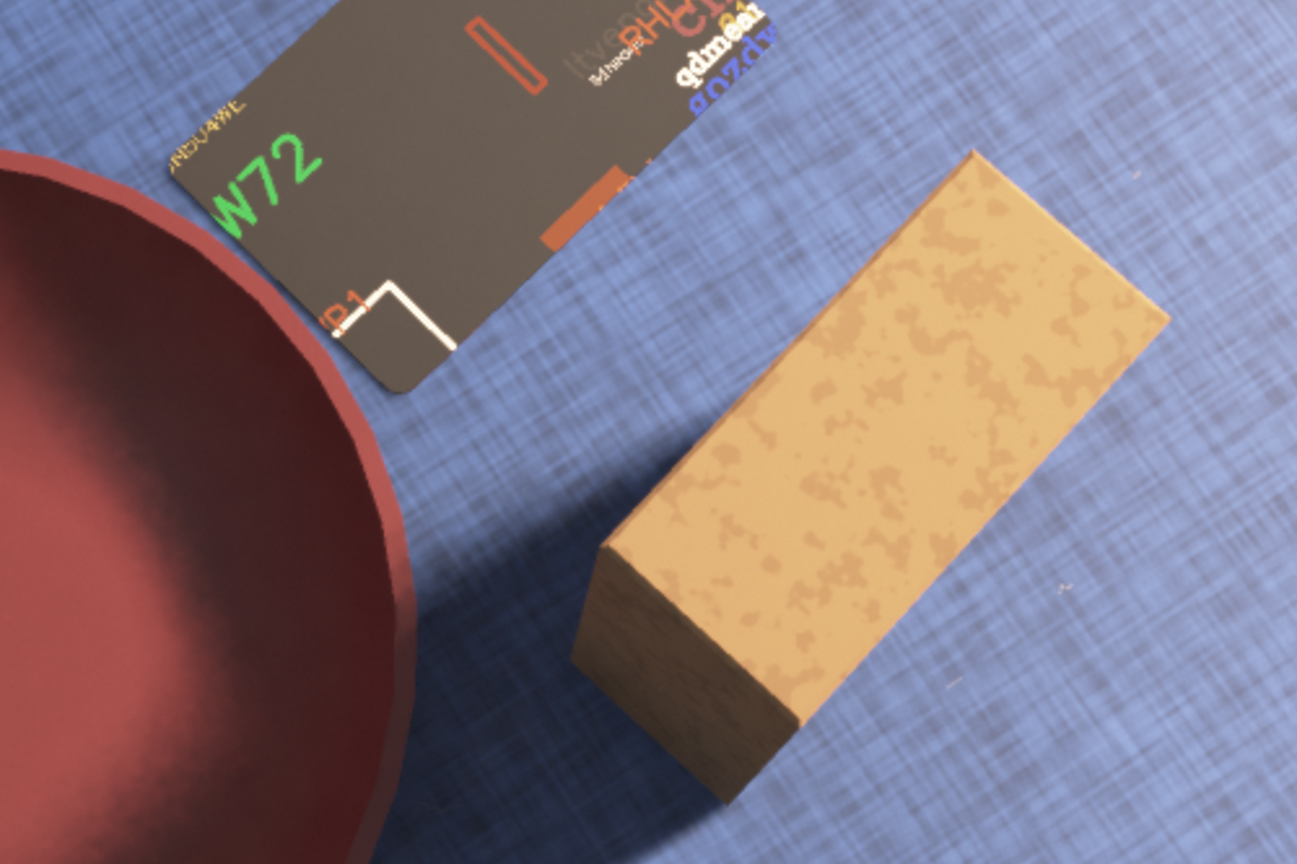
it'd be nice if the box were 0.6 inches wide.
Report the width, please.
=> Around 1.2 inches.
